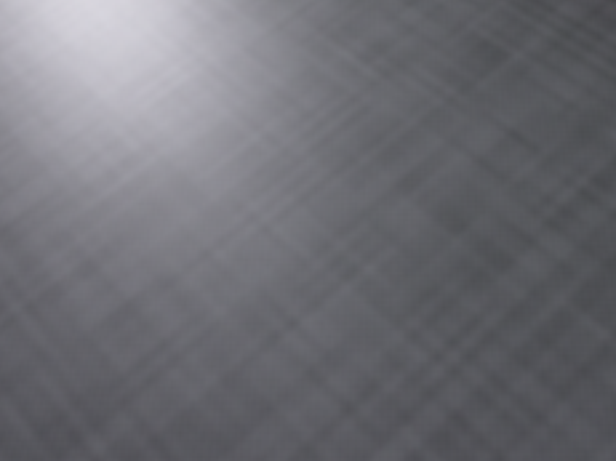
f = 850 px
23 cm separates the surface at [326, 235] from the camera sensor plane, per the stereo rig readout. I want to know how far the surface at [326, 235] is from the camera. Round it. 23 cm
